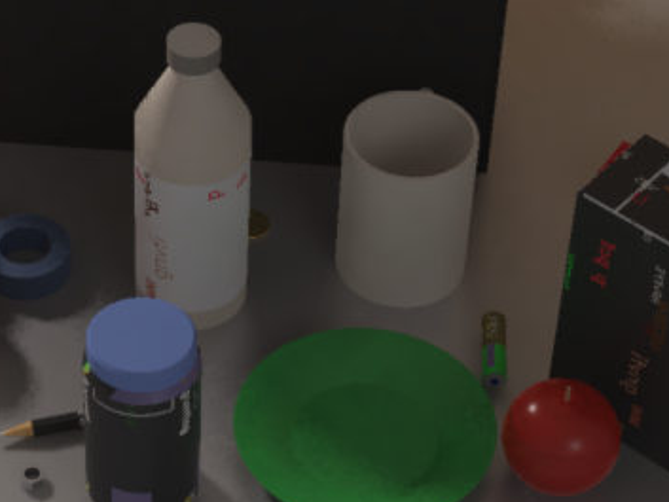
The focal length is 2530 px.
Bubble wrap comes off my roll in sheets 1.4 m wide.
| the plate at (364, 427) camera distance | 1.44 m |
